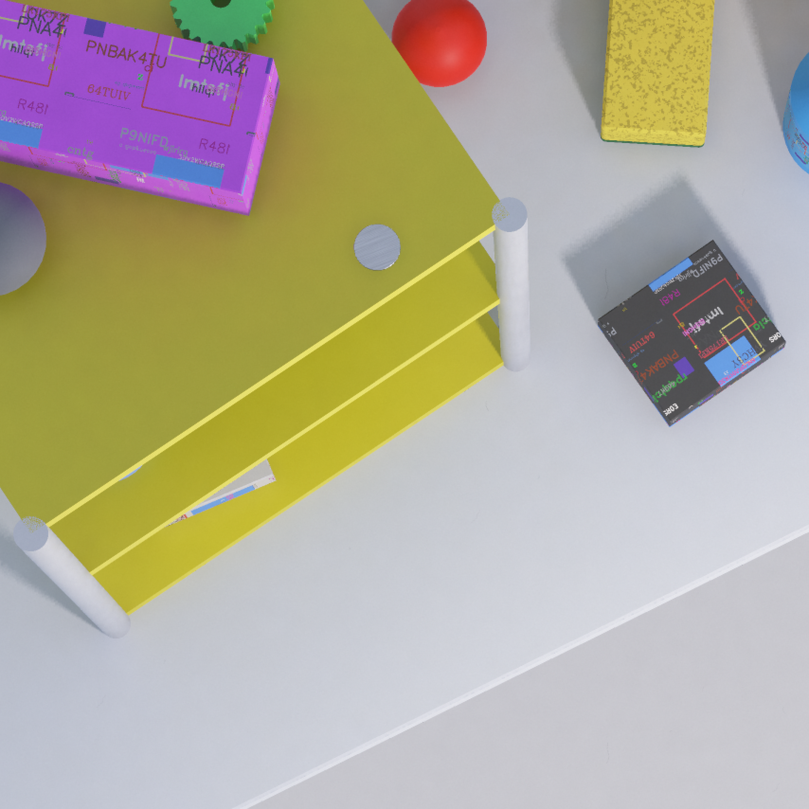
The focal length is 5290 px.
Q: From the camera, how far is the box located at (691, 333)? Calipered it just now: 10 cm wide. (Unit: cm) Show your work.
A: True size = 10.0 cm (as stated)
Endpoints: (632, 374), (750, 292)
Size in pixels = sqrt((750 - 632)**2 + (374 - 292)**2) = 144 px
Distance from the camera = focal length * true size / size in pixels = 5290 * 10.0 / 144 = 367.4 cm
